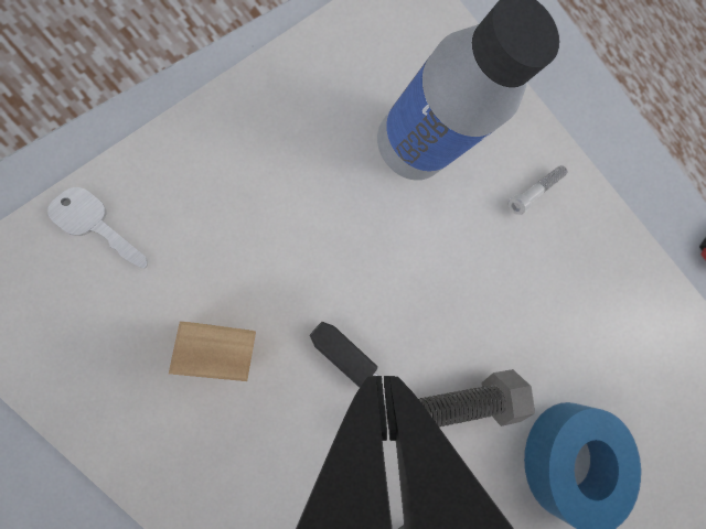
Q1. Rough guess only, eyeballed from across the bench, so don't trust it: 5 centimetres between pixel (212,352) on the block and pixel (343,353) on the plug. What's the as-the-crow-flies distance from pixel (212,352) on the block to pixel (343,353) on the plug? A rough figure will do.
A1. About 7 centimetres, straight-line.

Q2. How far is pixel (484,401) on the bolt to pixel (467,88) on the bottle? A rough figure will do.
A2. Around 15 centimetres.

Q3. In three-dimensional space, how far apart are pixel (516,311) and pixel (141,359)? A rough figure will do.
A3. It's about 21 centimetres.

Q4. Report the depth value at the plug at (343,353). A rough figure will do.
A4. Close to 20 centimetres.

